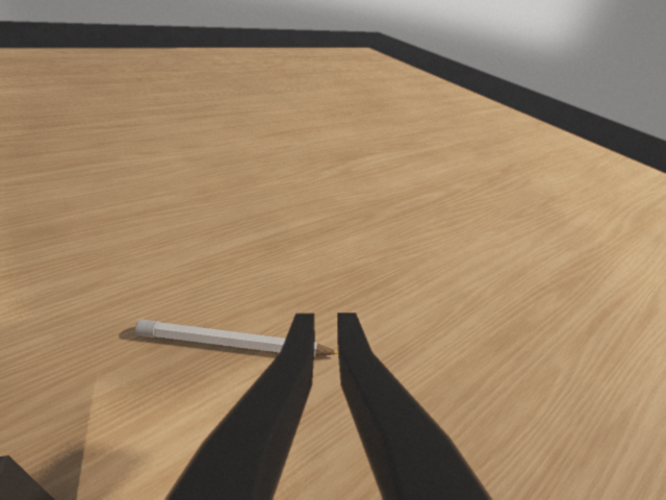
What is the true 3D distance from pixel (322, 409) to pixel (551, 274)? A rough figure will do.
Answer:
About 21 centimeters, straight-line.
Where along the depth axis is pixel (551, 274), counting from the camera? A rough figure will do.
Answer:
I'd say 28 centimeters.
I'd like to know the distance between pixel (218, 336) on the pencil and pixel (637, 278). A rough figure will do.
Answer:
Approximately 32 centimeters.
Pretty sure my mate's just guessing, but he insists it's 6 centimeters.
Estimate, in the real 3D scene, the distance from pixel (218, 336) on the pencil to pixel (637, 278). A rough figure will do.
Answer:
roughly 32 centimeters
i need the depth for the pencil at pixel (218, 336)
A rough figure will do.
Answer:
Roughly 18 centimeters from the viewpoint.
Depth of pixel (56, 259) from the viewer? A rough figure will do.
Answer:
Pixel (56, 259) sits about 22 centimeters away.
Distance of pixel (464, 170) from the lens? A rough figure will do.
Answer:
The depth is 40 centimeters.
